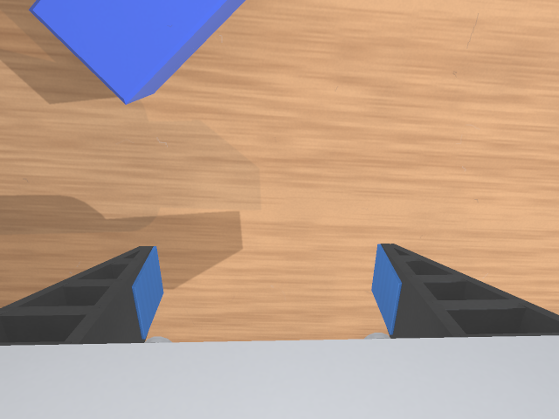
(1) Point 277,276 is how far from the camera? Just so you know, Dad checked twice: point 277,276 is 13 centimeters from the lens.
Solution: 13 centimeters.
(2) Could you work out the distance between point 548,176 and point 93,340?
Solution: 13.6 centimeters.
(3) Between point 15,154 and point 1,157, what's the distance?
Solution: 0.4 centimeters.
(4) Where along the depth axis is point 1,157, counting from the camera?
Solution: 10.9 centimeters.
